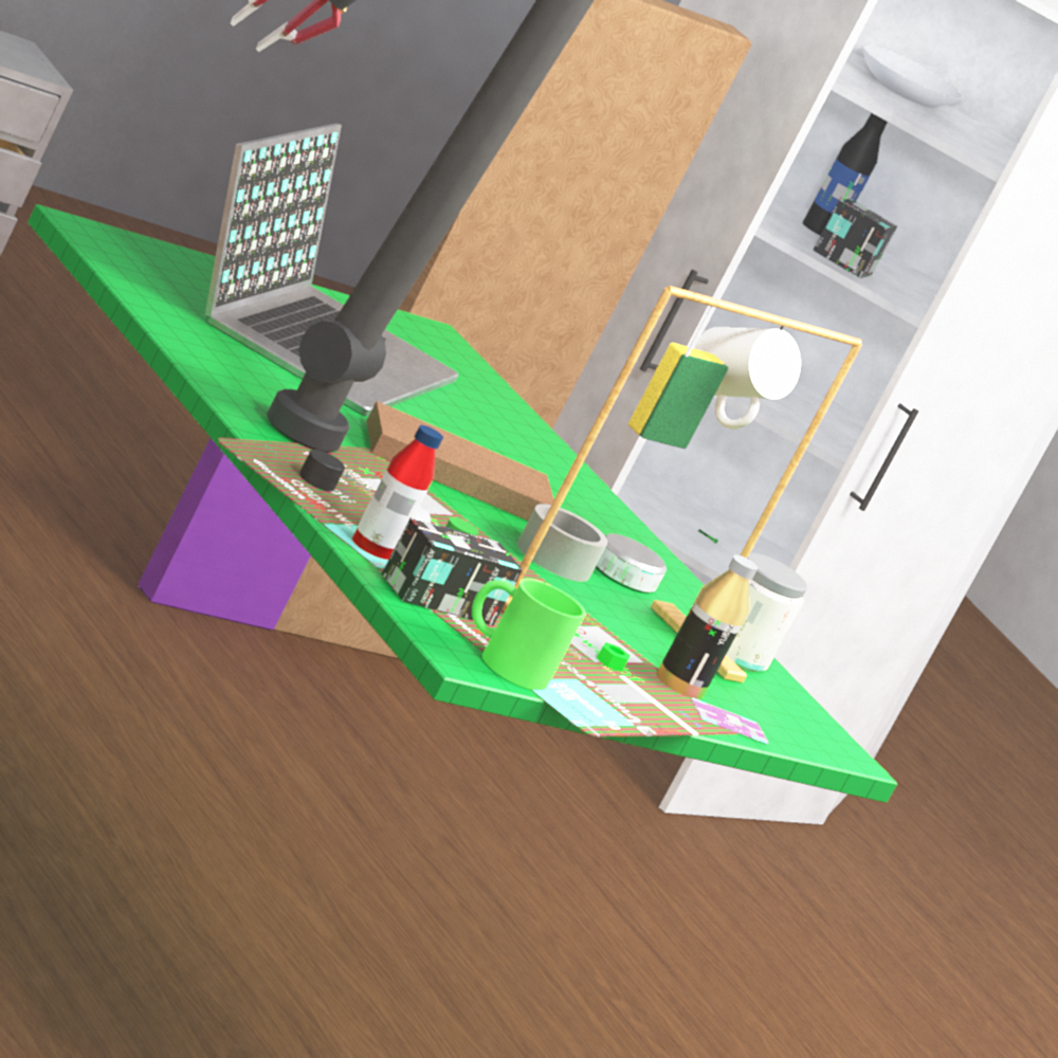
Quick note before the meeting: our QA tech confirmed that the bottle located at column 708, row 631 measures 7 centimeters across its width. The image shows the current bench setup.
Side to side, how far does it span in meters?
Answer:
0.07
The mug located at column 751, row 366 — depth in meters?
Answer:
5.99
